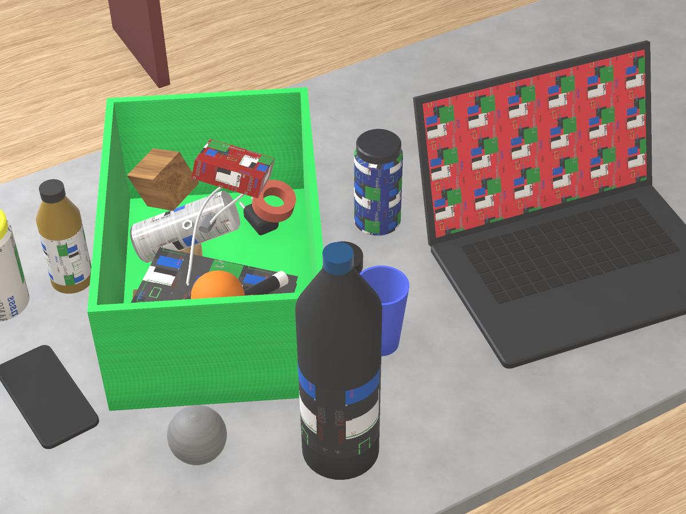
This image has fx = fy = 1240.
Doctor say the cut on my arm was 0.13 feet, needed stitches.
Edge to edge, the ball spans 0.2 feet.
